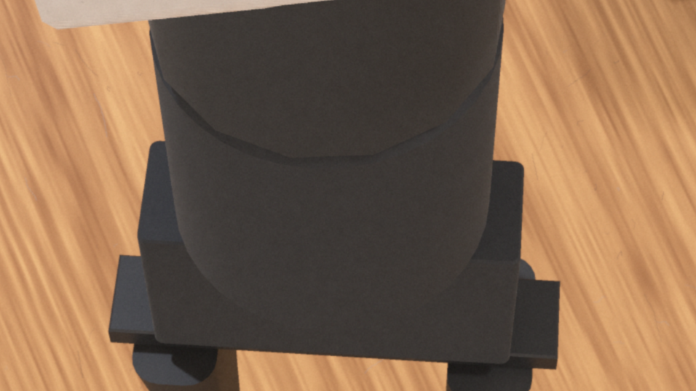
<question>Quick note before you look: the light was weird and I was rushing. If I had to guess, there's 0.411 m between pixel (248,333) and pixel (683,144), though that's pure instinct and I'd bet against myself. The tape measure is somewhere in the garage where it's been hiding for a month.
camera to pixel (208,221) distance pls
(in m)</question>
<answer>It's about 0.41 m away.</answer>
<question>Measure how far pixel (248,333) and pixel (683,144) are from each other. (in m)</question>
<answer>roughly 0.333 m</answer>
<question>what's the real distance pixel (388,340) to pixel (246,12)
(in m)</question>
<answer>Around 0.14 m.</answer>
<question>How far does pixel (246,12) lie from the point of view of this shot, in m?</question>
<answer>About 0.344 m from the camera.</answer>
